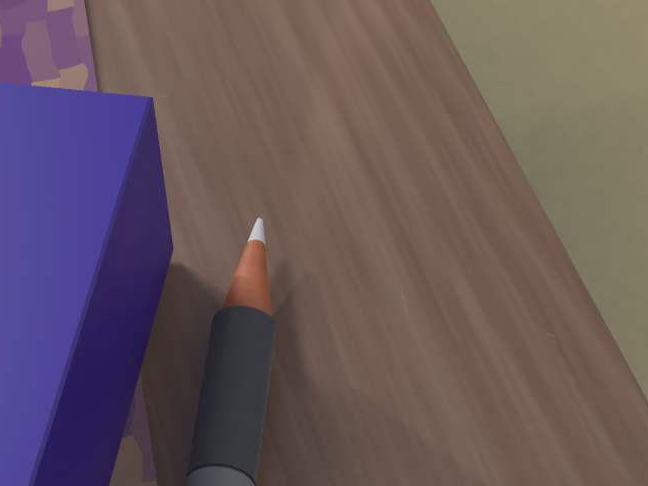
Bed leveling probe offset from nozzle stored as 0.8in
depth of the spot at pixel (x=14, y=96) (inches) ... 15.2
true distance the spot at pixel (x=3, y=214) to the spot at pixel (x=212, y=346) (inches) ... 2.6
